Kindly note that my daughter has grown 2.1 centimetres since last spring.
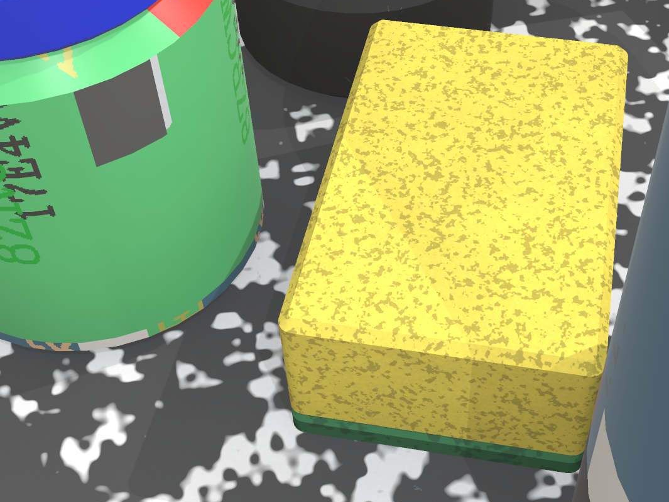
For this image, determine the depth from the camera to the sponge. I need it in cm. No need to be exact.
21 centimetres
